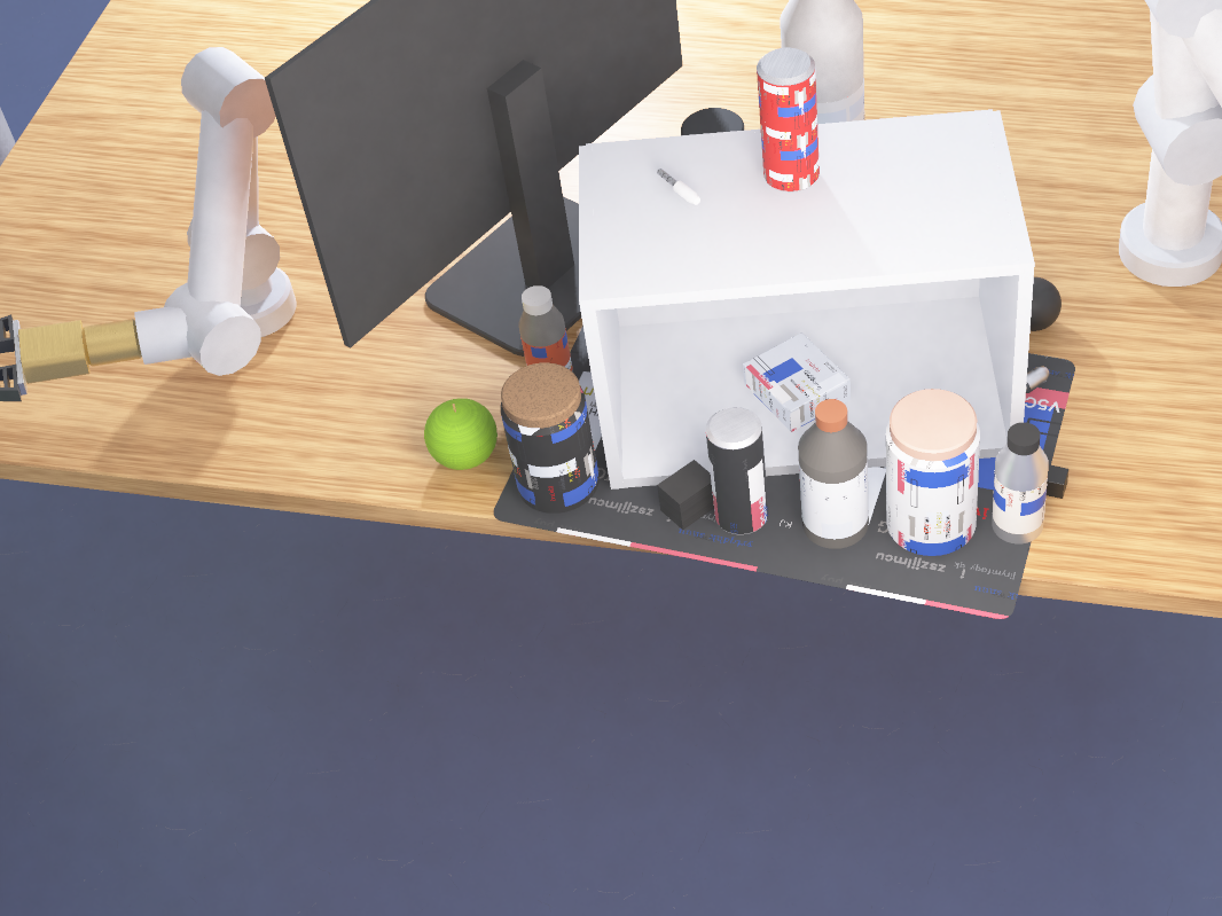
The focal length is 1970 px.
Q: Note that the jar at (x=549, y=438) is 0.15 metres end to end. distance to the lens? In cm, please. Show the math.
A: Real size ≈ 15.0 cm, as given
Edge pixels: (535, 363), (561, 511)
Apparent size = √((561 - 535)² + (511 - 363)²) = 150 px
Distance = focal length · real size / apparent size = 1970 · 15.0 / 150 = 197.0 cm
